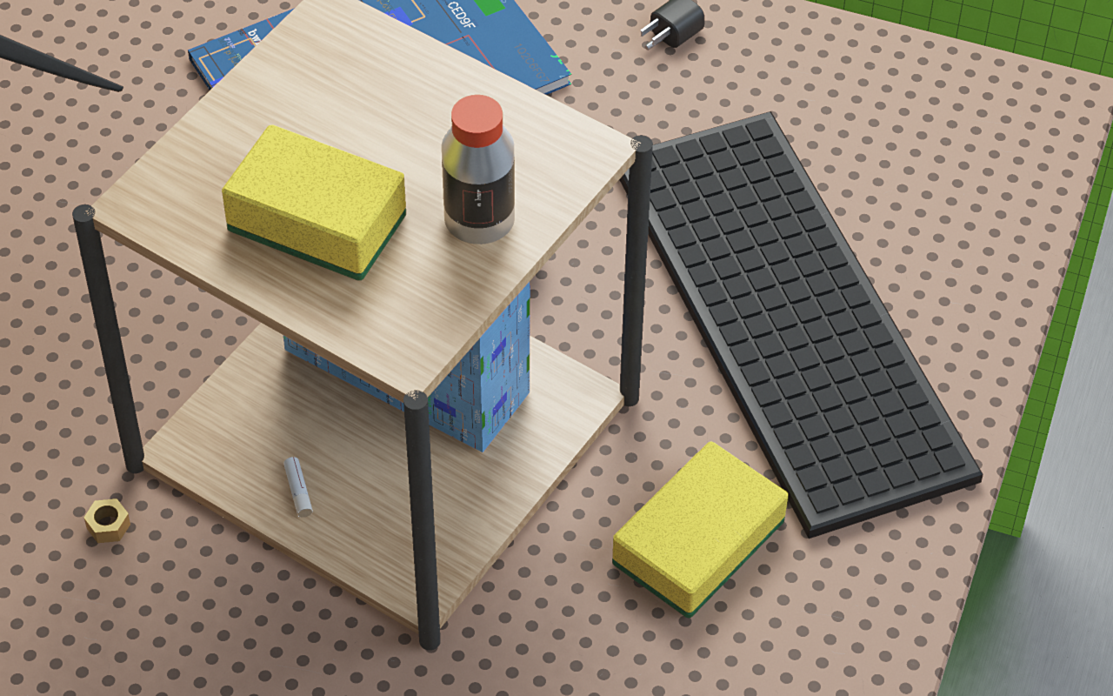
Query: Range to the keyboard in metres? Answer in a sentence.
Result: Measured from the camera, the keyboard is 1.89 meters away.
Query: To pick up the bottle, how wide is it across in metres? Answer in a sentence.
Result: Measured across, the bottle comes to 0.04 meters.
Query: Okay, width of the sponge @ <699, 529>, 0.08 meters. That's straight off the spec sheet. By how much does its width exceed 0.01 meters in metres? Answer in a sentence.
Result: It works out to 0.07 meters.
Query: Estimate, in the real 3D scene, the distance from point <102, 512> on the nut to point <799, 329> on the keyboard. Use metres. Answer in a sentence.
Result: Taking depth into account, point <102, 512> on the nut and point <799, 329> on the keyboard are 0.54 meters apart.
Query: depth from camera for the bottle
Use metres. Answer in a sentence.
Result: The bottle has a depth from the camera of 1.68 meters.
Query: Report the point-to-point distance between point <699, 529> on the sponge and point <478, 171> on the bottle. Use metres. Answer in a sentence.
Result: In the real scene, point <699, 529> on the sponge and point <478, 171> on the bottle are separated by 0.36 meters, point to point.
